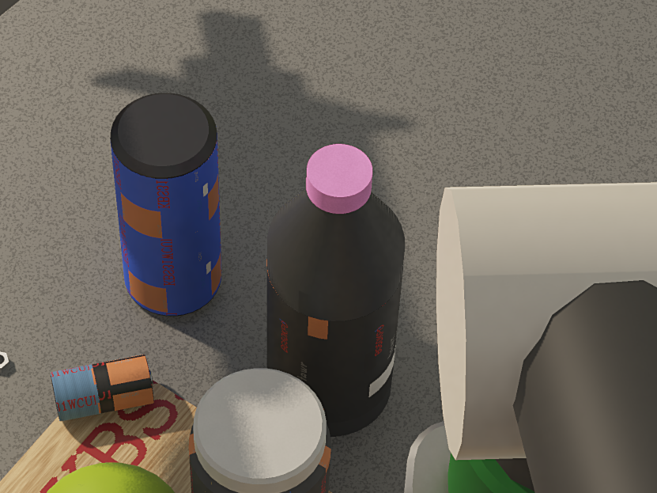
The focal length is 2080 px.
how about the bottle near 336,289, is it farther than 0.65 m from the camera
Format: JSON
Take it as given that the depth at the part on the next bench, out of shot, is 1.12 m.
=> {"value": true}
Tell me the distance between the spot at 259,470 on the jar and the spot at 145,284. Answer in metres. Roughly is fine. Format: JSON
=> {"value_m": 0.18}
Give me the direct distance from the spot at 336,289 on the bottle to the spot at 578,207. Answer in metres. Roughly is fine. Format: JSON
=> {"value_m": 0.4}
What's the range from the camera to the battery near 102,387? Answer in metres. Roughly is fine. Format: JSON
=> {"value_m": 1.07}
